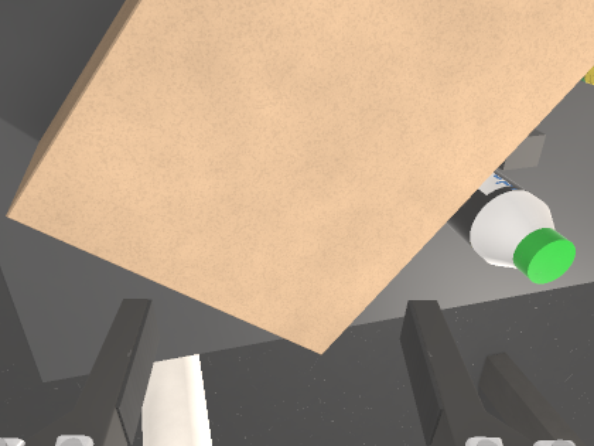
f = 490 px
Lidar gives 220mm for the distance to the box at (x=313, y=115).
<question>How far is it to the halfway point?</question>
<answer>110mm</answer>
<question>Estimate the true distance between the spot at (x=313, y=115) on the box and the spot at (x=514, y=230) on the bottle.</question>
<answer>151mm</answer>
